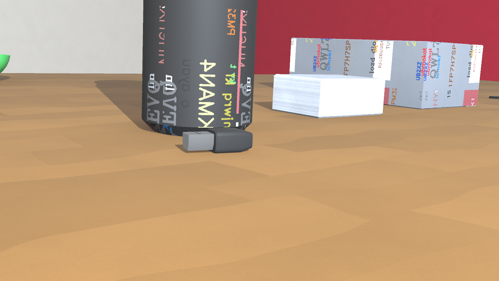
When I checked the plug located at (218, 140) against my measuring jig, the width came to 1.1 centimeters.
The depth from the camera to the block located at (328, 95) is 40.5 centimeters.
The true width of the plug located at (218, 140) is 1.1 centimeters.
